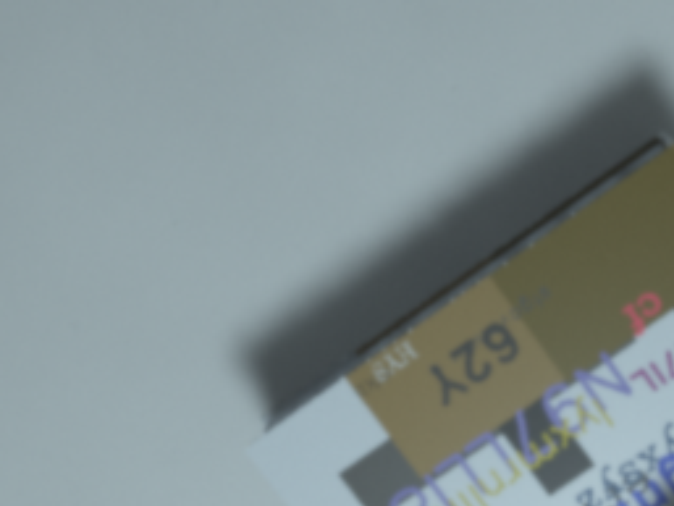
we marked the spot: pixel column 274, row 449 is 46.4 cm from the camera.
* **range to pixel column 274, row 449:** 46.4 cm
